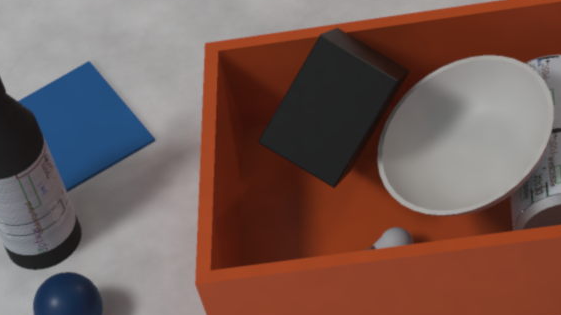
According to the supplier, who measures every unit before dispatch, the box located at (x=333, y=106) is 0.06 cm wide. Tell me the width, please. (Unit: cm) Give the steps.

0.06 cm can't be right, so I'll go by the picture.
Depth: about 134.6 cm
Edge pixels: (292, 82), (374, 130)
Apparent size = sqrt((374 - 292)^2 + (130 - 82)^2) = 95 px
Focal length: about 2280 px
True size = depth * apparent size / focal length = 134.6 * 95 / 2280 = 5.6 cm
